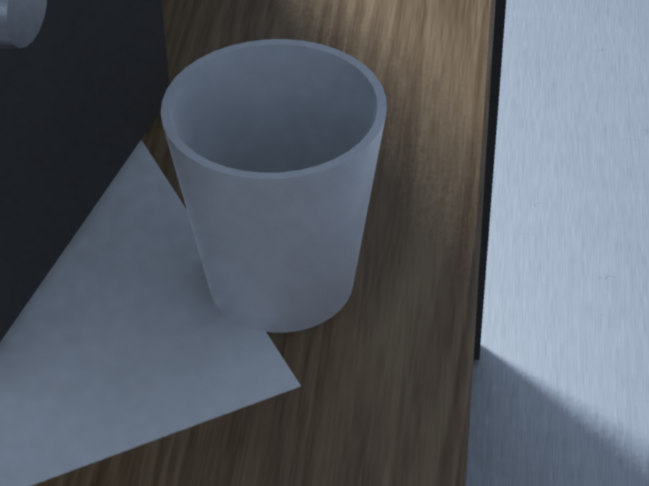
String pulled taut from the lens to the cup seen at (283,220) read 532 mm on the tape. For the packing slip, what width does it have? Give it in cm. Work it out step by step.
Depth ≈ 53.2 cm (from the question)
Endpoints: (174, 165), (368, 202)
Size in the image = √((368 − 174)² + (202 − 165)²) = 197 px
Focal length ≈ 1640 px
Real size = depth × size in the image ÷ focal length = 53.2 × 197 ÷ 1640 = 6.4 cm
